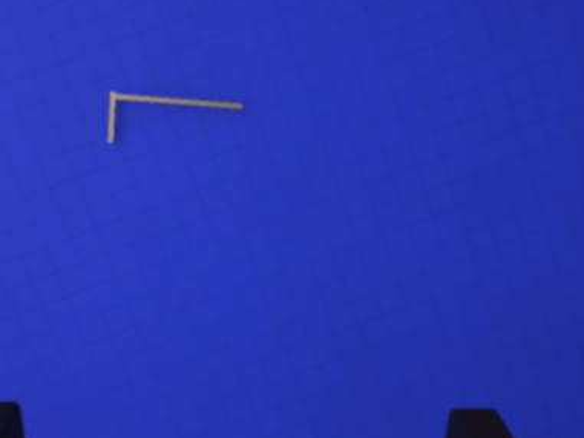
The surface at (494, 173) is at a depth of 25.2 centimeters.
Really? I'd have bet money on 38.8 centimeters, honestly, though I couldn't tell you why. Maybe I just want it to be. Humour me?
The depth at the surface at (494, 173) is 25.2 centimeters.
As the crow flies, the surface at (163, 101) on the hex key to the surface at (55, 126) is 4.3 centimeters.
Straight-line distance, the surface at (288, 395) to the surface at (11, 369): 11.4 centimeters.
